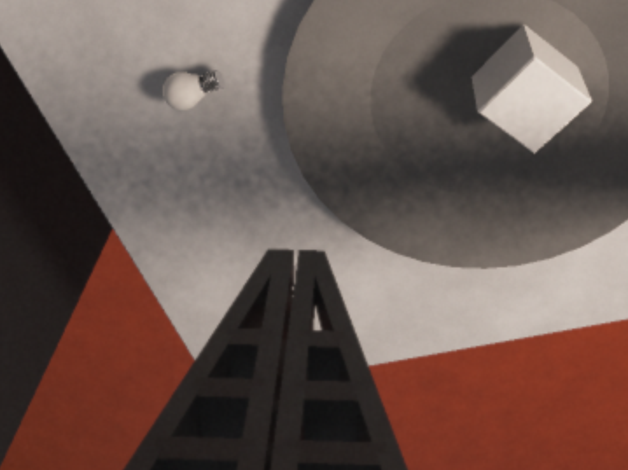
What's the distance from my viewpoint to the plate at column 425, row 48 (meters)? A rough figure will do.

0.45 m

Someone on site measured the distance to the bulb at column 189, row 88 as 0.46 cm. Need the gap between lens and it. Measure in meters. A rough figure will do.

About 0.46 m, going by the photo. Is 0.46 cm a typo?

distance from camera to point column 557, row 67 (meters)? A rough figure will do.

0.42 m

